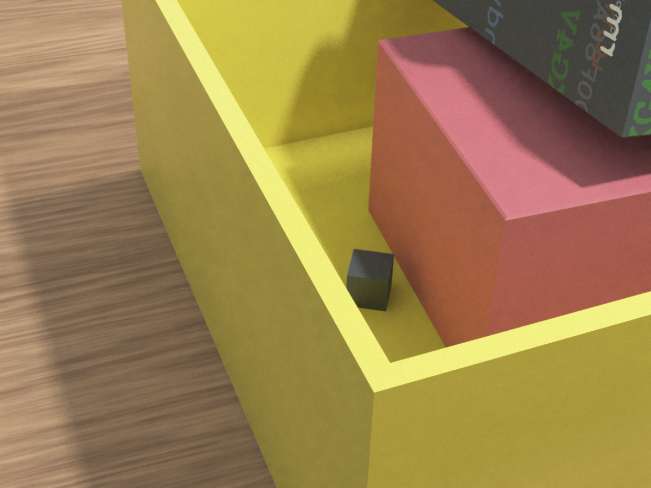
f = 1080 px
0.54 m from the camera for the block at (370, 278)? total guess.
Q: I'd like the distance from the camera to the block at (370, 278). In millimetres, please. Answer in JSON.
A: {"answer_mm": 417}
